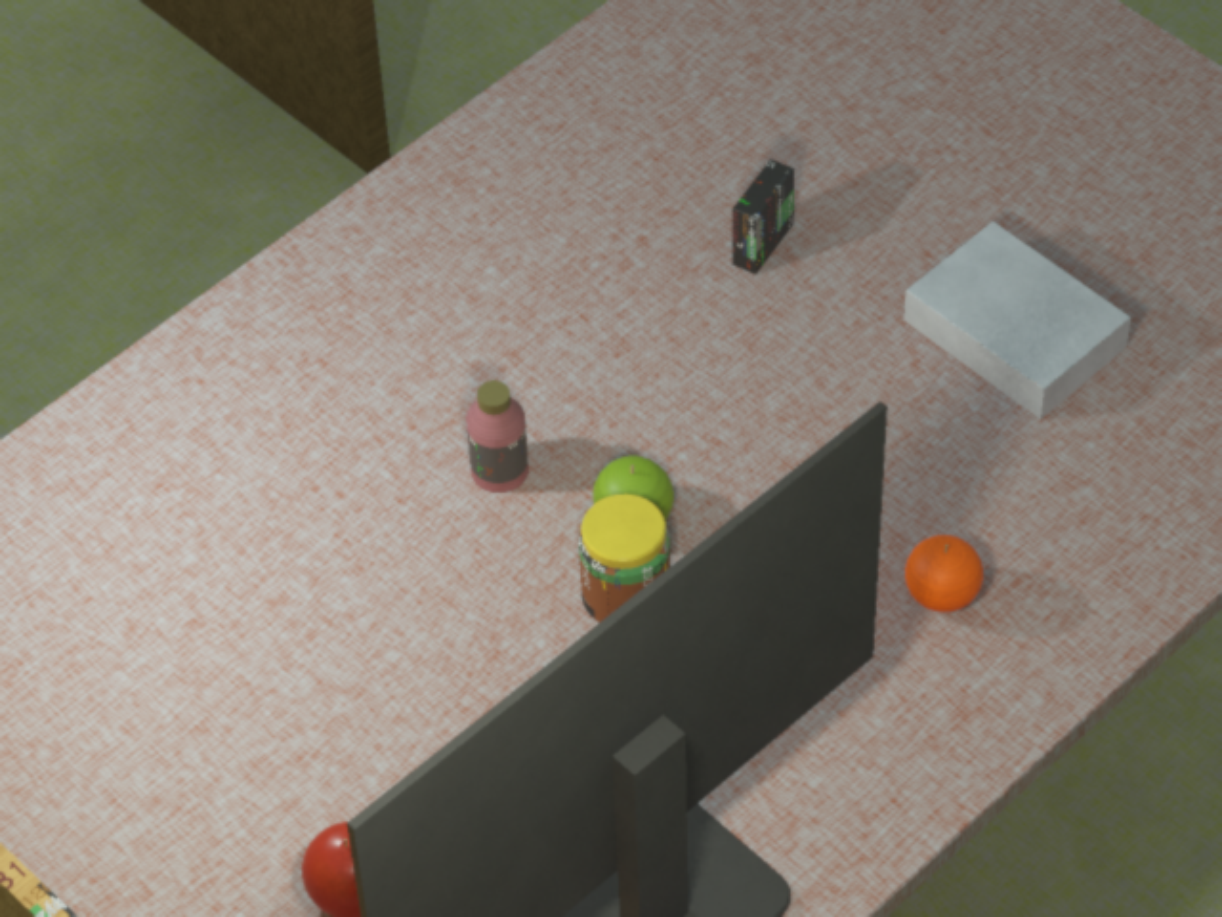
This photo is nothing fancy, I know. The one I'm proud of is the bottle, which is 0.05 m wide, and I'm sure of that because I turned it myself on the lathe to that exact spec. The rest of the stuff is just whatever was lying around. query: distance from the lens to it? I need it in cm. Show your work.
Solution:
Actual span = 5.0 cm (your figure)
Edges: (467, 439), (526, 433)
Apparent span = √((526 − 467)² + (439 − 433)²) = 59 px
Focal length ≈ 3560 px
Depth = focal length × actual span ÷ apparent span = 3560 × 5.0 ÷ 59 = 301.7 cm
